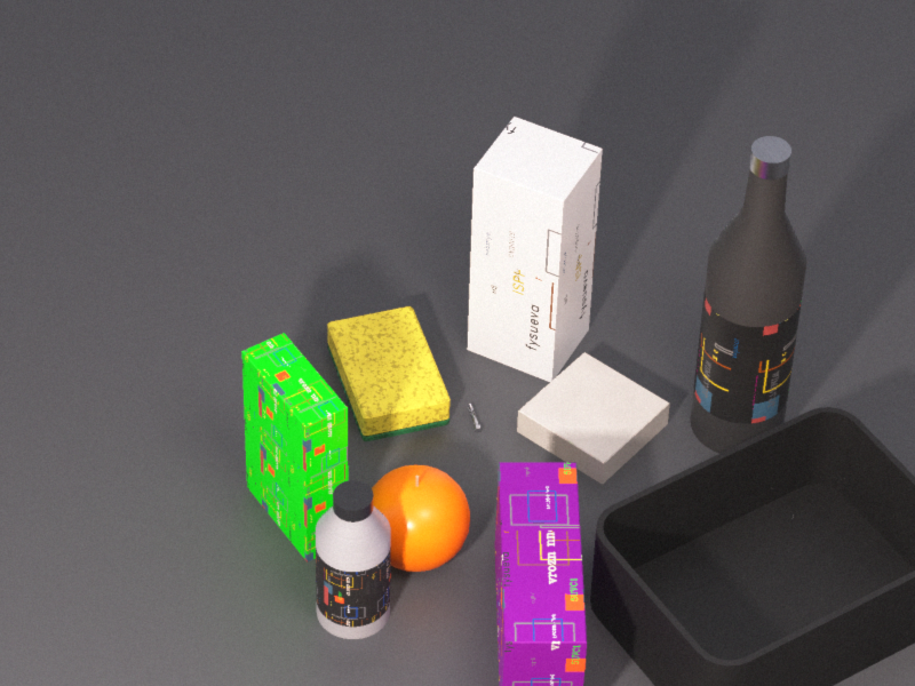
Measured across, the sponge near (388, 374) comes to 8 cm.
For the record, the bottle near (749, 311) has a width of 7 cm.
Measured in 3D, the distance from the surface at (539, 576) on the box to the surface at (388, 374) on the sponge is 28 cm.
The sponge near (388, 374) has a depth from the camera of 241 cm.
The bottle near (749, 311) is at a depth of 228 cm.
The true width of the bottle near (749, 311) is 7 cm.
